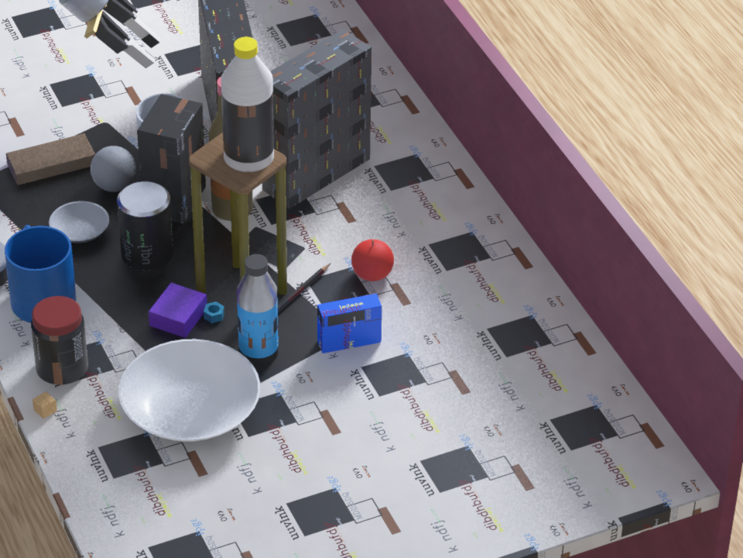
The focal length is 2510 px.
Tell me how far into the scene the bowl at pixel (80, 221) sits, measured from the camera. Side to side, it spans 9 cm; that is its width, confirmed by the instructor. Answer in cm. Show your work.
Actual span ≈ 9.0 cm (from the question)
Edge pixels: (49, 222), (108, 222)
Span in pixels = 108 − 49 = 59 px
Depth = focal length × actual span ÷ span in pixels = 2510 × 9.0 ÷ 59 = 382.9 cm
